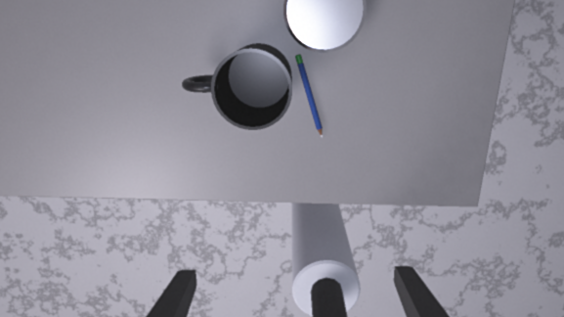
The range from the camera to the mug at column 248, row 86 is 47.5 centimeters.
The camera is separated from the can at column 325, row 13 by 41.9 centimeters.
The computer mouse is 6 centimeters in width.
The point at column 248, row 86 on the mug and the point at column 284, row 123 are 6.1 centimeters apart.
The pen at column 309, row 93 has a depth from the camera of 47.2 centimeters.
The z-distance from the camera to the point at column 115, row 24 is 46 centimeters.
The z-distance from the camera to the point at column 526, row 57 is 120.7 centimeters.
